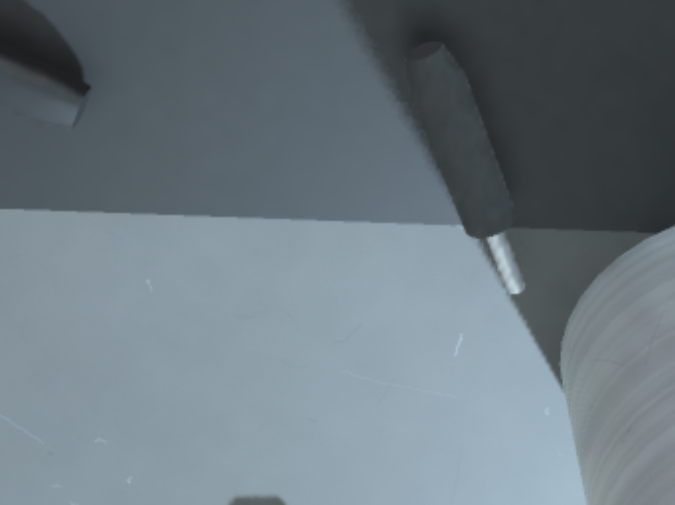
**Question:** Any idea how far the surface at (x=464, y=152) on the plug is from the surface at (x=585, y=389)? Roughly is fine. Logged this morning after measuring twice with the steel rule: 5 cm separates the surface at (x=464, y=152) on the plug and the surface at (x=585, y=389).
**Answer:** 5 cm

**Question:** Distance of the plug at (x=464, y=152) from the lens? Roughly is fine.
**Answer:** 15 cm

